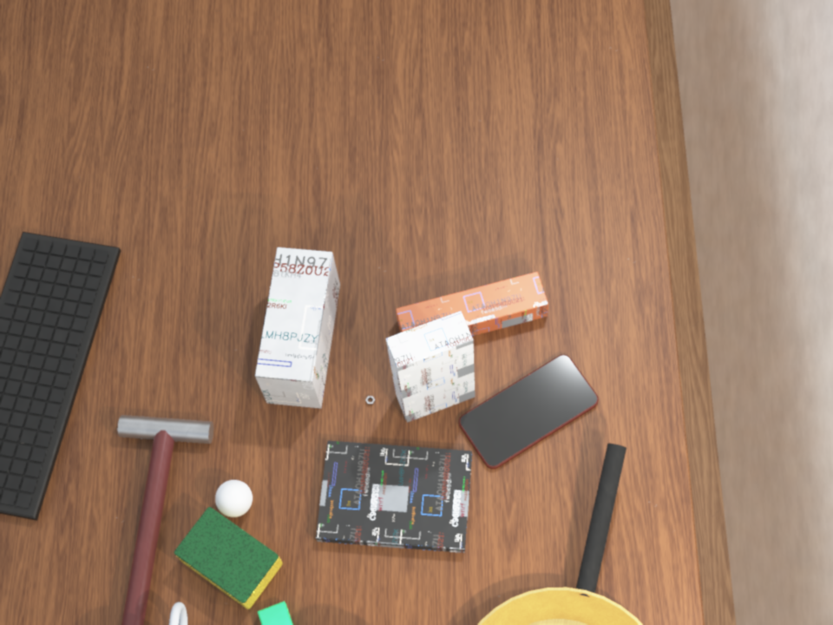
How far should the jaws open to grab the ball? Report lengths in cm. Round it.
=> 4 cm
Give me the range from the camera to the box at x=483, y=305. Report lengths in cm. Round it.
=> 168 cm
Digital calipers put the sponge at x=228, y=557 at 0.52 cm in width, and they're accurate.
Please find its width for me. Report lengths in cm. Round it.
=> Roughly 7 cm. The 0.52 cm figure must have the wrong number or unit.
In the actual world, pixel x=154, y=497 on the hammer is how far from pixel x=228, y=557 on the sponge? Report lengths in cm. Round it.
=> 12 cm
